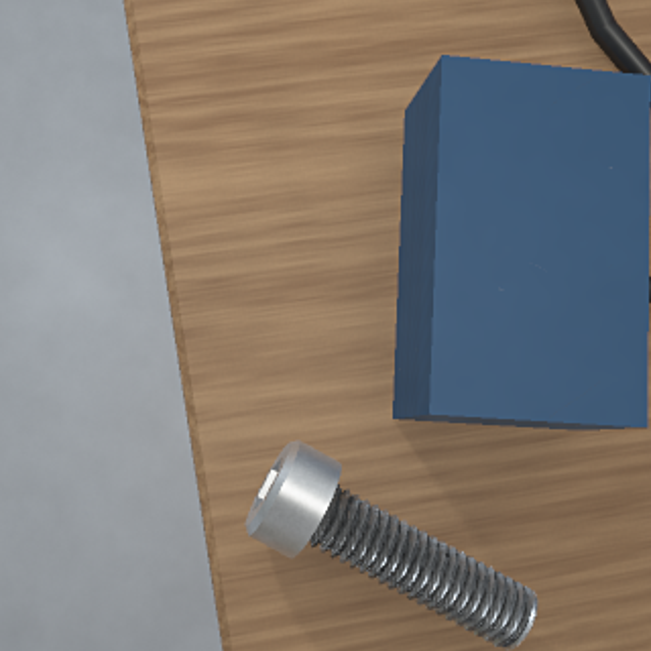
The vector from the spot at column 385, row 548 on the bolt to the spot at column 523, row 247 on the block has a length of 2.9 in.
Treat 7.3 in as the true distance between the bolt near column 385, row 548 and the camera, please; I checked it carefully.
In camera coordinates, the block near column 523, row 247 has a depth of 7.4 in.
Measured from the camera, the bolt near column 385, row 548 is 7.3 in away.
